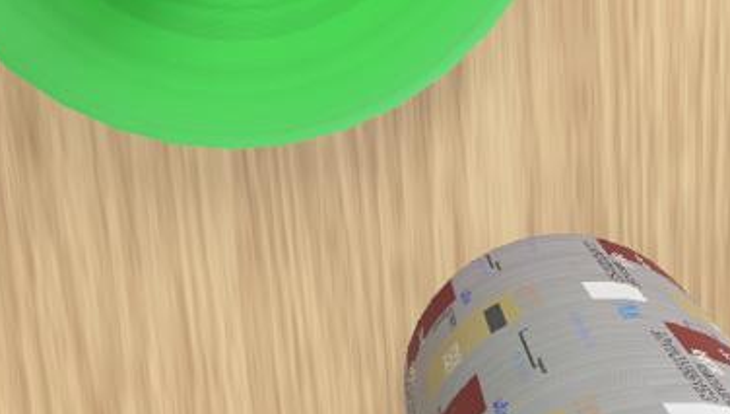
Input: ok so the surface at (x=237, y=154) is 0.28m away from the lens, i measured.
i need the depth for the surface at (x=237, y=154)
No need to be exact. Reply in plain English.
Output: 0.28m.
